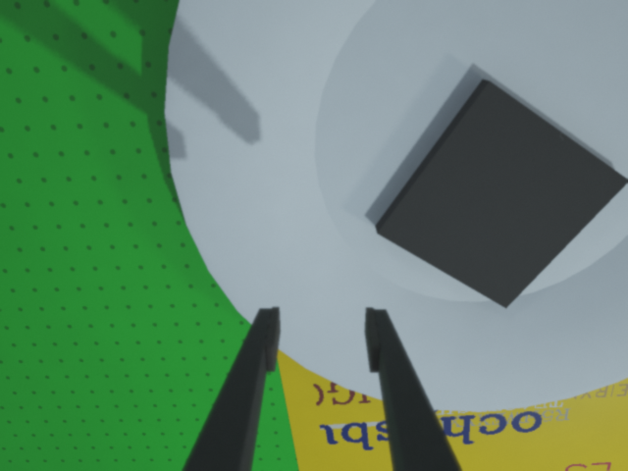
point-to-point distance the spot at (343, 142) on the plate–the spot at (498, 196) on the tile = 0.06 m
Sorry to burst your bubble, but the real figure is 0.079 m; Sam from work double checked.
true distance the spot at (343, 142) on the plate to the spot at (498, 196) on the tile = 0.079 m
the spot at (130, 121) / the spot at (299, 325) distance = 0.136 m
